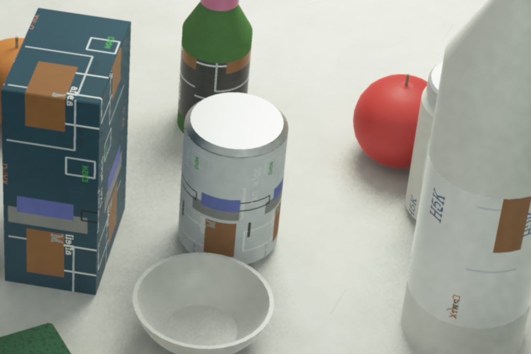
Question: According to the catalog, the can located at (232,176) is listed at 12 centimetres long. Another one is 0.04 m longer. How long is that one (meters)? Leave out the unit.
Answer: 0.16

